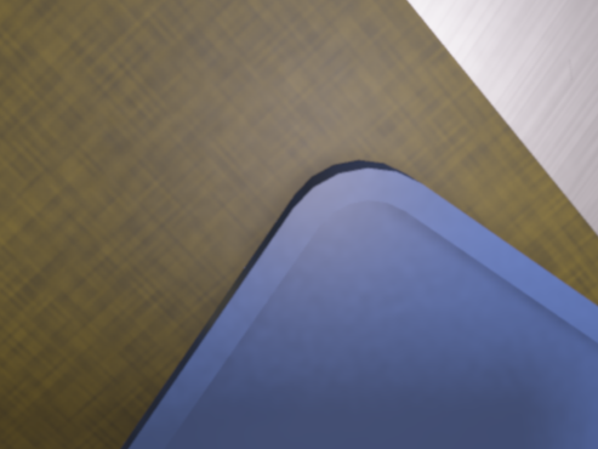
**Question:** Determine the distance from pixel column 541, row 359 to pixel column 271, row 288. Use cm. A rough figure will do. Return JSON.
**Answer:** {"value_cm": 5}

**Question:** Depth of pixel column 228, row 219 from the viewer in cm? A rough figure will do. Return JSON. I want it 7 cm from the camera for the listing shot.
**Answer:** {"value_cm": 10}

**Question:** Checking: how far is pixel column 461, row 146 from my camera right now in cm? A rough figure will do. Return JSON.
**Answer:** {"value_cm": 10}

